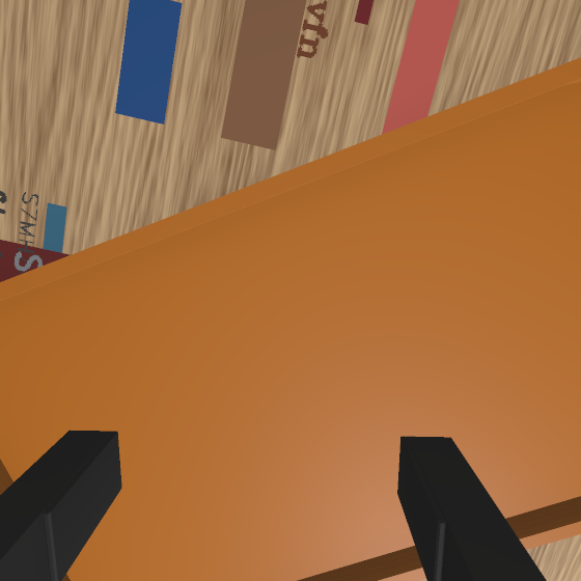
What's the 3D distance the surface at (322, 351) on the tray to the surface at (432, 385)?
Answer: 49 mm
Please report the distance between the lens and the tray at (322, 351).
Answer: 176 mm
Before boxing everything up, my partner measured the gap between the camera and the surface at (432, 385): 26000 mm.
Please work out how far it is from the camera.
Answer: That 26000 mm doesn't fit this picture. I'd estimate 178 mm.
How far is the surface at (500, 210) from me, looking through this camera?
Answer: 163 mm
